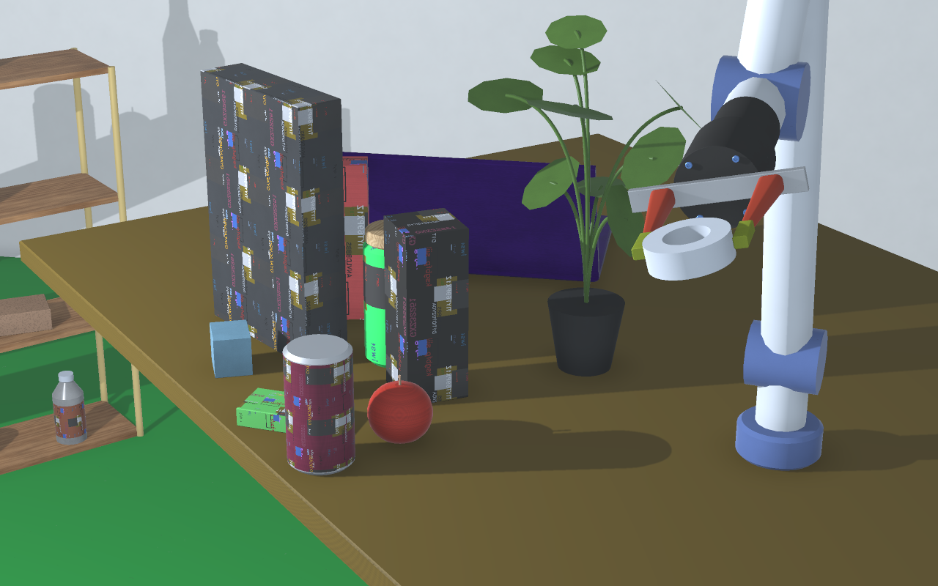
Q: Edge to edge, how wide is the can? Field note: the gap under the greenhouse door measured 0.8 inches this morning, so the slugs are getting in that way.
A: 2.5 inches, roughly.
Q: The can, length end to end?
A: Somewhere around 5.3 inches.
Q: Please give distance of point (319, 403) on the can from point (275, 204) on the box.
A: Around 12.2 inches, point to point.
